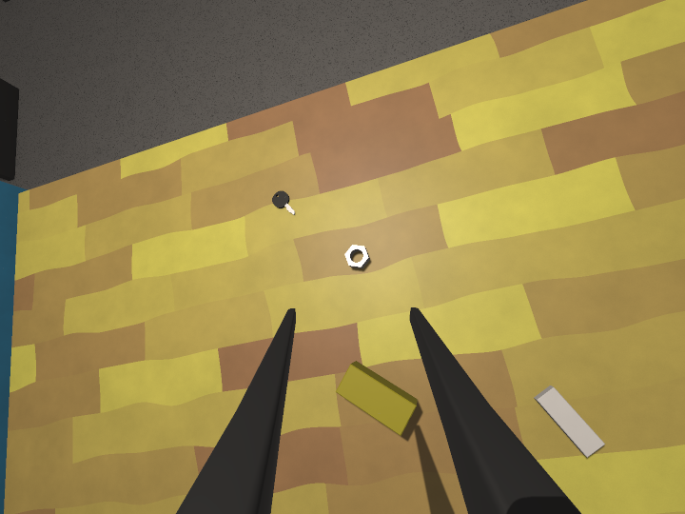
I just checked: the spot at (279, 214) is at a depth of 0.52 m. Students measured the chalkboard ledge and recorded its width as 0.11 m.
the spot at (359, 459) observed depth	0.43 m
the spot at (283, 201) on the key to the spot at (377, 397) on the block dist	0.31 m
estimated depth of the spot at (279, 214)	0.52 m
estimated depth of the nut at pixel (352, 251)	0.47 m
